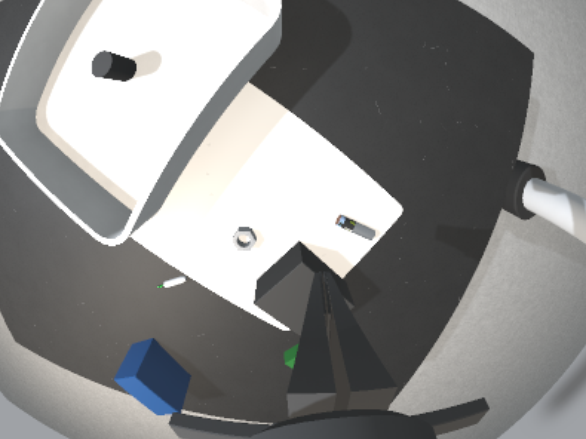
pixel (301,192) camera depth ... 30.6 cm
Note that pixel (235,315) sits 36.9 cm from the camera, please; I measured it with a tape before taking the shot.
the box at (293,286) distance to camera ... 28.7 cm
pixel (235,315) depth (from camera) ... 36.9 cm
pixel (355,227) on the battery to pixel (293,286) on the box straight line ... 10.1 cm
